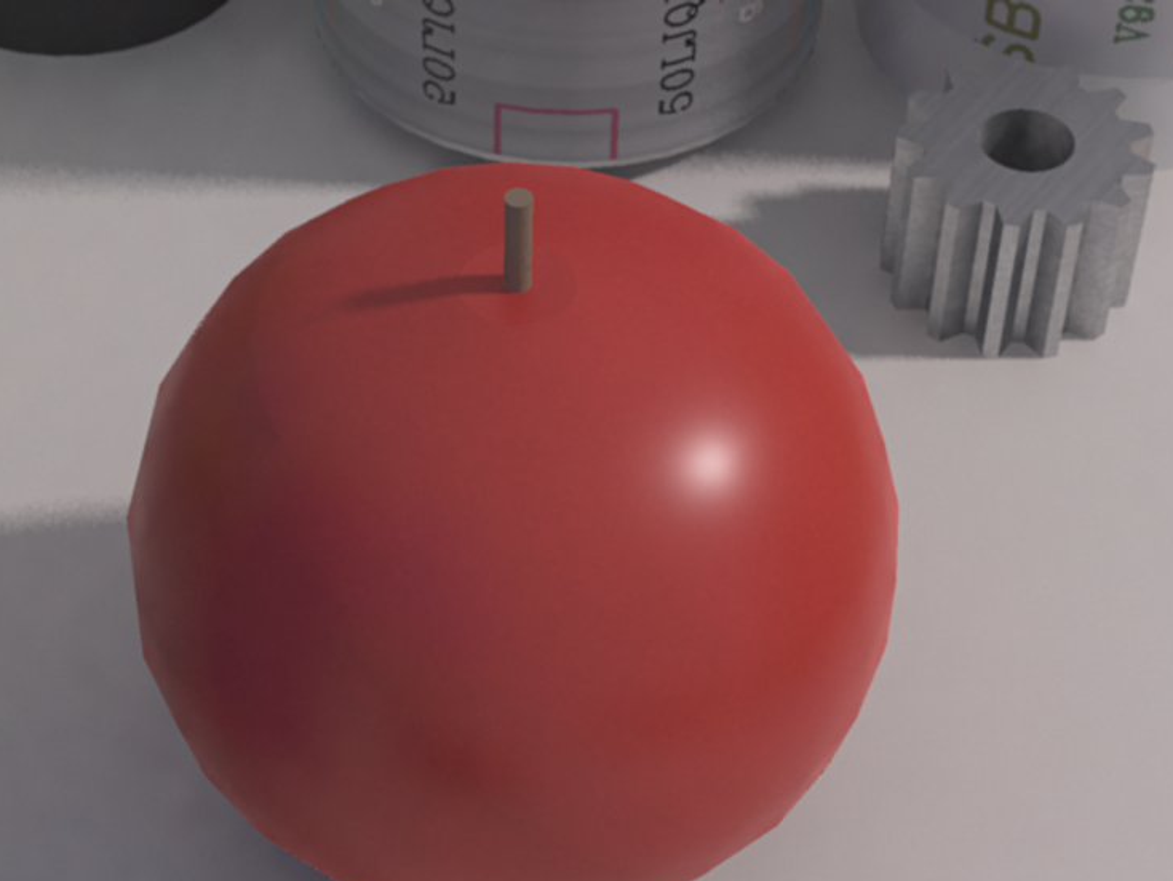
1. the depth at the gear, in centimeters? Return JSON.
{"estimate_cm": 37.1}
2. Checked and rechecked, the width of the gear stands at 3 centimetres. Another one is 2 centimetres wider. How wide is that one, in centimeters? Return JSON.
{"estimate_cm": 5}
